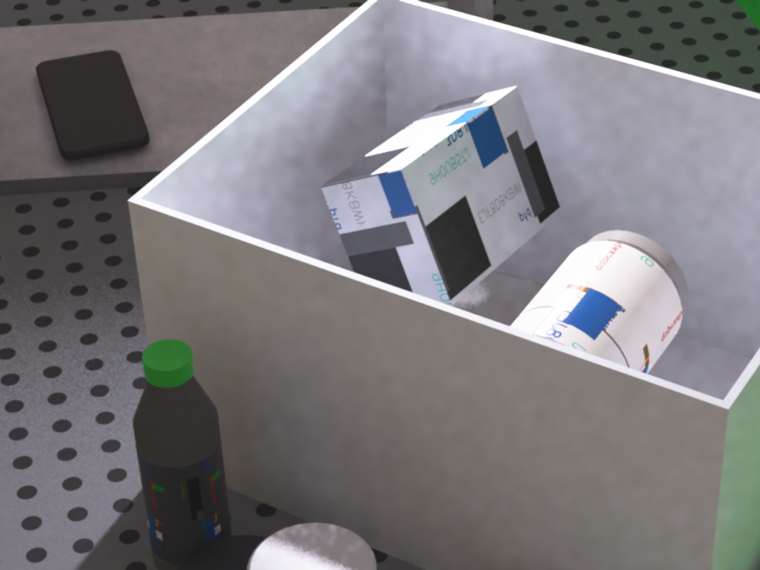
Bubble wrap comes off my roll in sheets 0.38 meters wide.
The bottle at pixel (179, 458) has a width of 0.052 meters.
